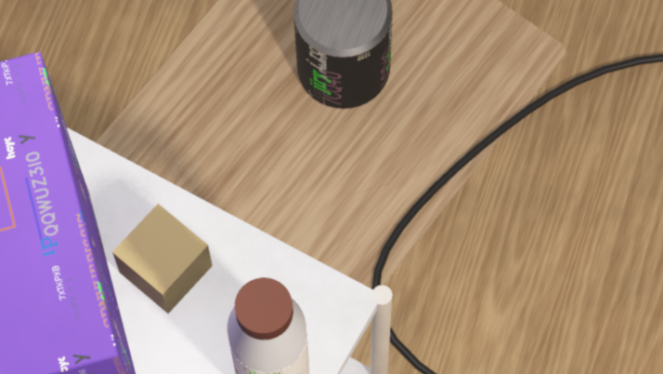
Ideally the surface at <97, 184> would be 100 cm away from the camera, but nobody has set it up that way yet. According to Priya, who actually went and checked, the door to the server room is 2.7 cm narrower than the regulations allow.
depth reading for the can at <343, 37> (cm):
153.5
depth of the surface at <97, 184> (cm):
123.3
